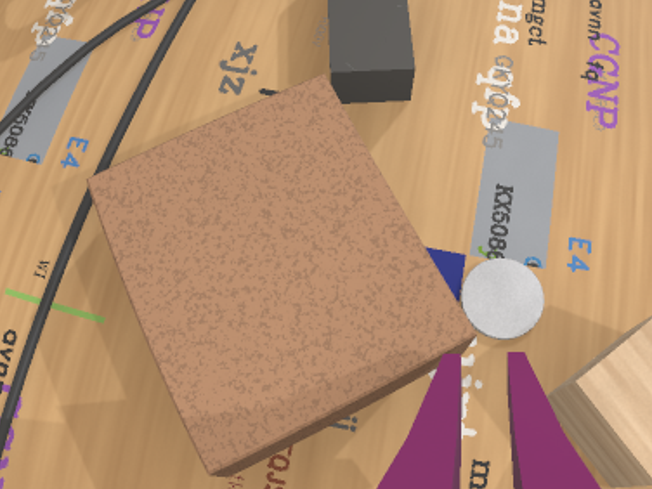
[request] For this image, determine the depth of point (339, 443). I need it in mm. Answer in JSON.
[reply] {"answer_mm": 193}
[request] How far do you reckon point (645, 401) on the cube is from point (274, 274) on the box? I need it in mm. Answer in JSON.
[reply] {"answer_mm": 101}
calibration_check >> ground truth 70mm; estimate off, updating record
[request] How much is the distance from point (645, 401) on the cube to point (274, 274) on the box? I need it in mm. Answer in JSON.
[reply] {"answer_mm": 70}
